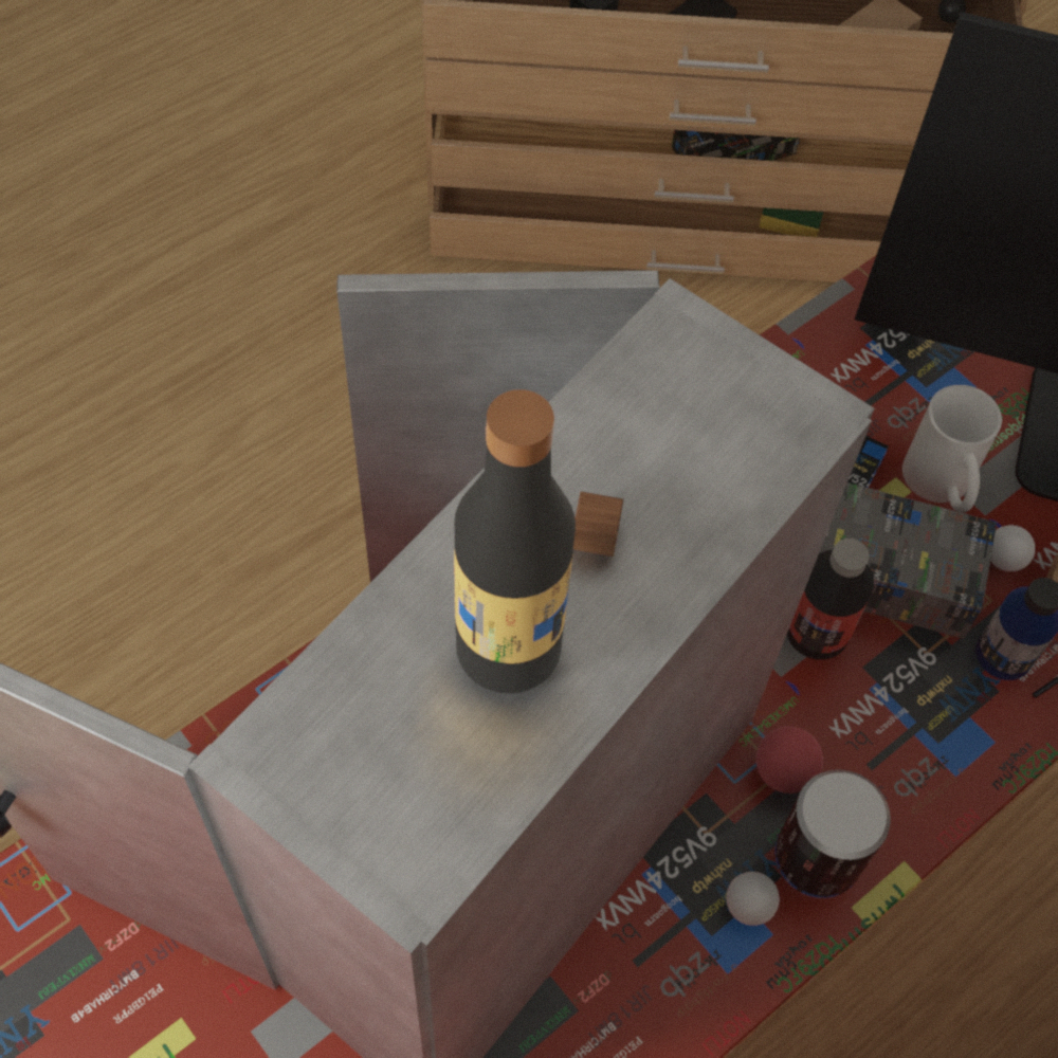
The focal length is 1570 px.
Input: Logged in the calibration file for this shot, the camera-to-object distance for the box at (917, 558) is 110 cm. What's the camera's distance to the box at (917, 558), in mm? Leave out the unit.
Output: 1100
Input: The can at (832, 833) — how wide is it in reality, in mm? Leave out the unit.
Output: 55
